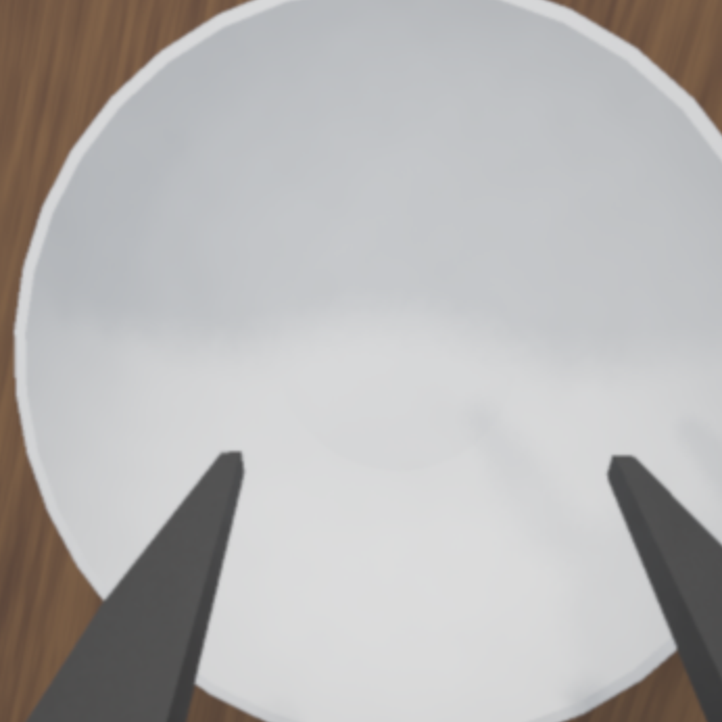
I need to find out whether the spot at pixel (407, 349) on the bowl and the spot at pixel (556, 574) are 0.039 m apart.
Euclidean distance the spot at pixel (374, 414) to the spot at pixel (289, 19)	0.119 m.
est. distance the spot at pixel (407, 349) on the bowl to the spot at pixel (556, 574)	0.08 m.
